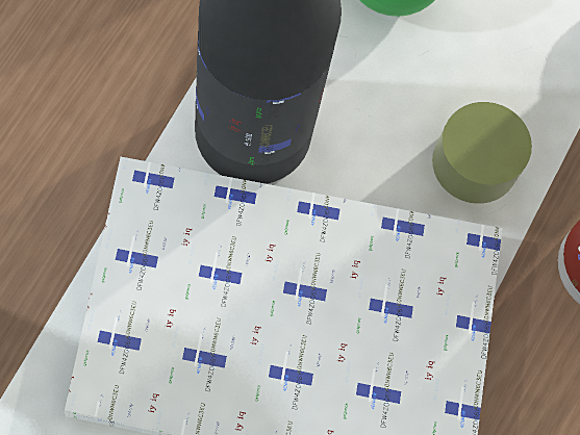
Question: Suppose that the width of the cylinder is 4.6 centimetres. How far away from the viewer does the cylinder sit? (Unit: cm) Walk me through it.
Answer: Real span = 4.6 cm, as given
Opposite edges: (441, 132), (521, 172)
Span in the image = sqrt((521 - 441)^2 + (172 - 132)^2) = 89 px
Focal length ≈ 1480 px
Distance = focal length * real span / span in the image = 1480 * 4.6 / 89 = 76.5 cm
